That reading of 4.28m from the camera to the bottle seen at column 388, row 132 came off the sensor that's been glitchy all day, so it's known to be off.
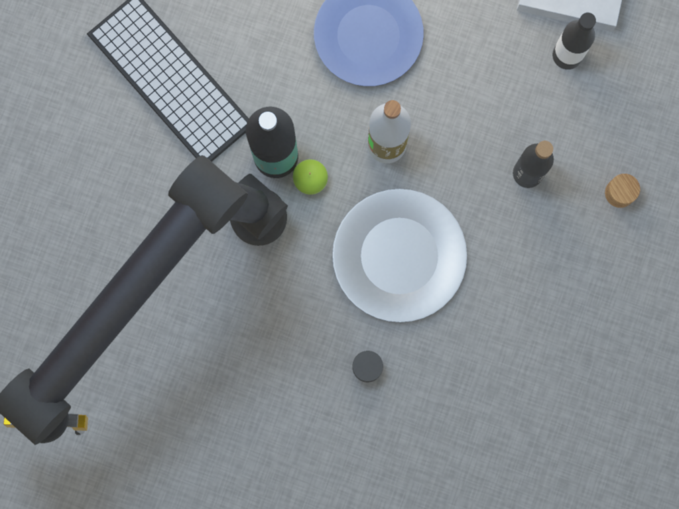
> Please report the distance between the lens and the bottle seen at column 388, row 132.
2.52m
